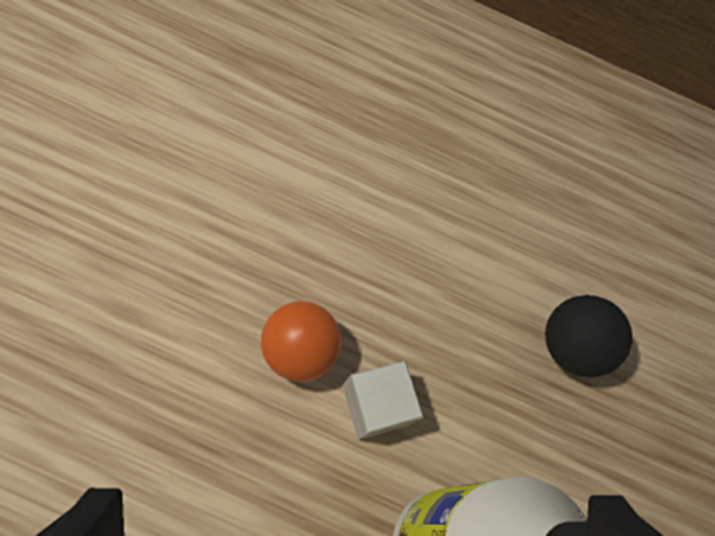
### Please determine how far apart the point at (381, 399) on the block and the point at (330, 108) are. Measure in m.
0.242 m

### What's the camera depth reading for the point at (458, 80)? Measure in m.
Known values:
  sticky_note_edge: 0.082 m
0.53 m

